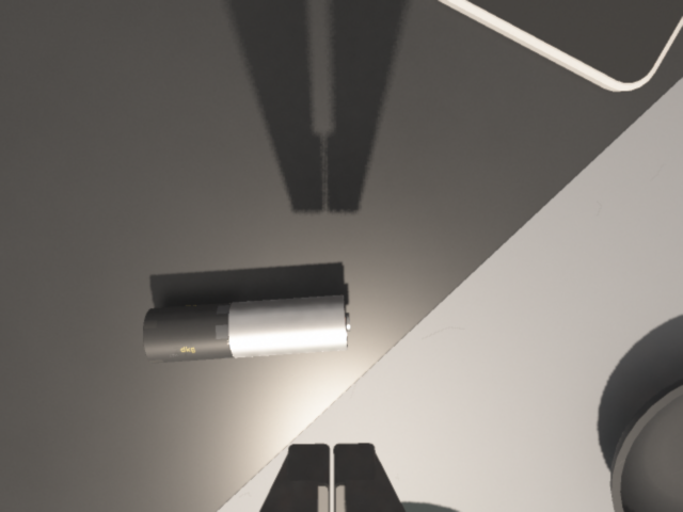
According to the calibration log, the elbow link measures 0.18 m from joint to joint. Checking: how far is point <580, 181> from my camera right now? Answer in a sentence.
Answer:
The camera is 0.189 m from point <580, 181>.
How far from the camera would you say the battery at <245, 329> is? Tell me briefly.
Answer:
0.182 m.
